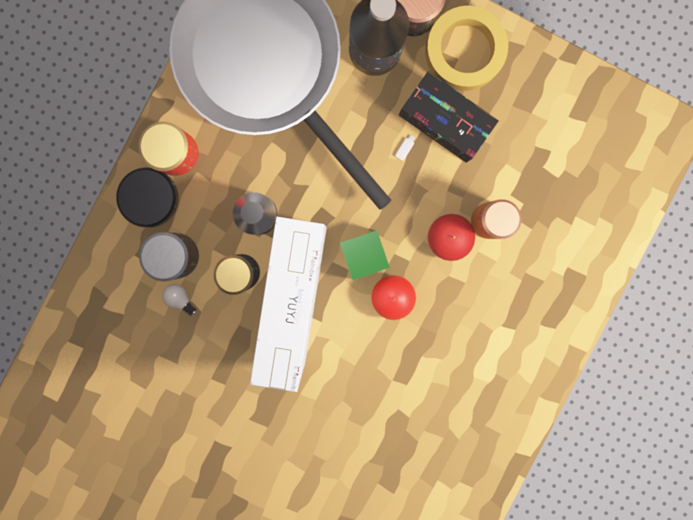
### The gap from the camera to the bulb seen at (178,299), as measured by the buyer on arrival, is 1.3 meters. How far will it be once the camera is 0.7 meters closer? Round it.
0.6 meters

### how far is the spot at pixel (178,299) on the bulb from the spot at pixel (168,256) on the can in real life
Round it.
about 0.1 meters

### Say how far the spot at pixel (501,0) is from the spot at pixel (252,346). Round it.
about 0.9 meters

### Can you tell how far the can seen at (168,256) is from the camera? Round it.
about 1.2 meters

